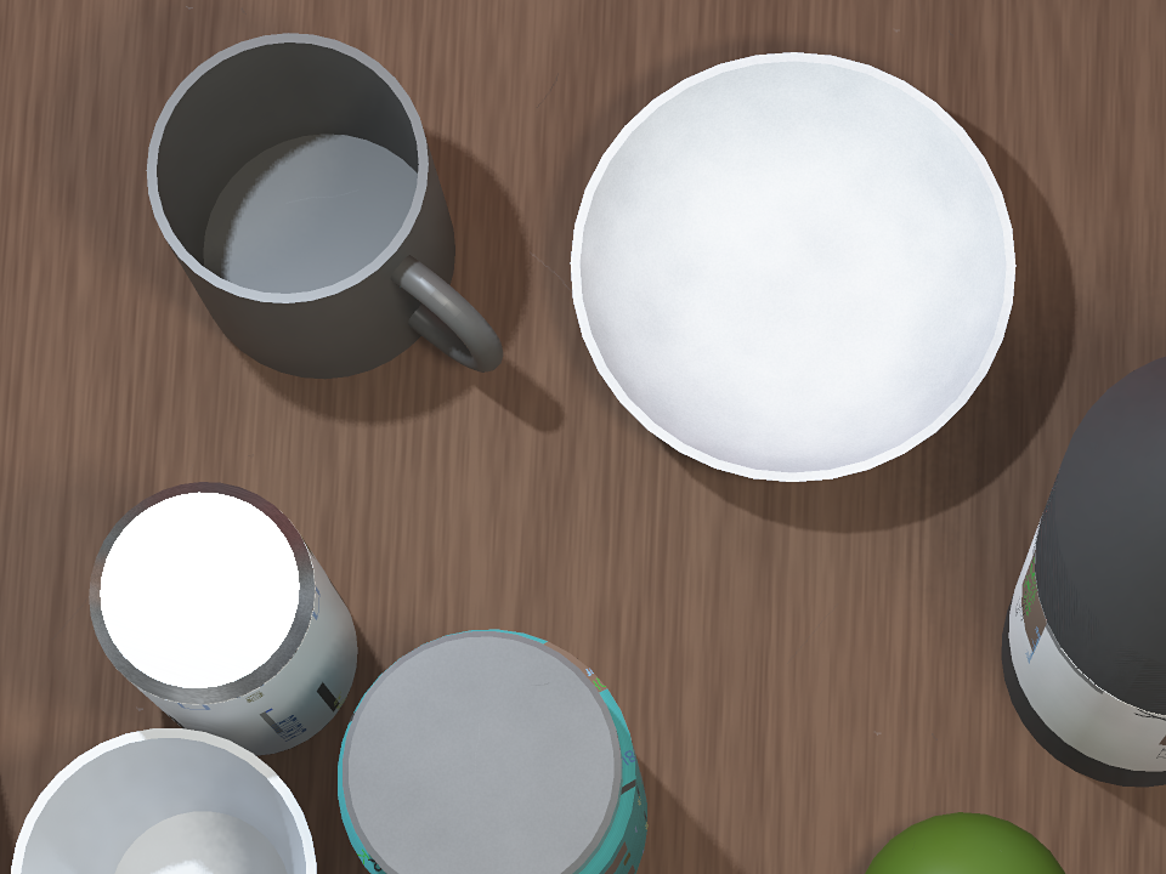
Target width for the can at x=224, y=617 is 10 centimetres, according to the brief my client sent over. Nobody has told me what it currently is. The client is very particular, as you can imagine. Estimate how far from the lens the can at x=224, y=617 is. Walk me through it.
Actual span ~ 6.4 cm
Endpoints: (151, 699), (301, 537)
Apparent span = sqrt((301 - 151)**2 + (699 - 537)**2) = 221 px
Focal length ~ 3670 px
Distance = focal length * actual span / apparent span = 3670 * 6.4 / 221 = 106.3 cm
